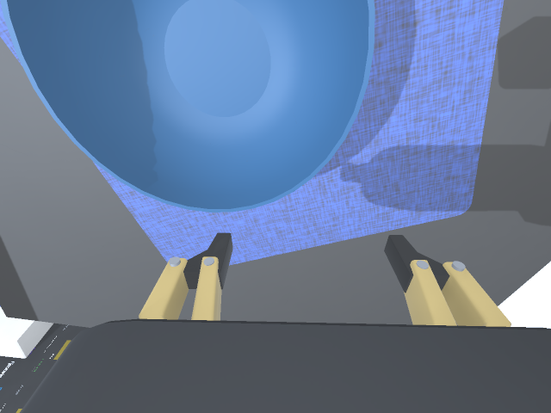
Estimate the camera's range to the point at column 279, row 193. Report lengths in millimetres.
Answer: Around 183 mm.
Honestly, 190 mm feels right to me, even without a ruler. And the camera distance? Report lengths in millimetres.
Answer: Around 183 mm.
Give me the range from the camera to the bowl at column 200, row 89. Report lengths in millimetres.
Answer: Around 199 mm.
